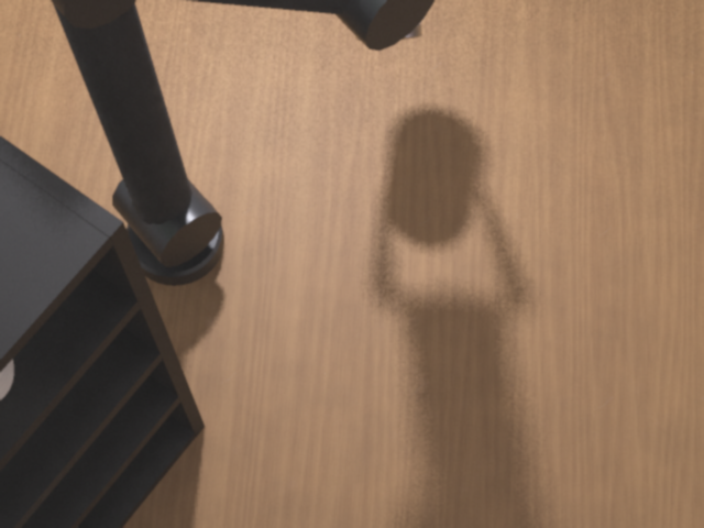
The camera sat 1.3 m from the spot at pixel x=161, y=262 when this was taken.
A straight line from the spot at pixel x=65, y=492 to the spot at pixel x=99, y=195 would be 0.37 m long.
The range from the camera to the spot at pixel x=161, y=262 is 1.3 m.
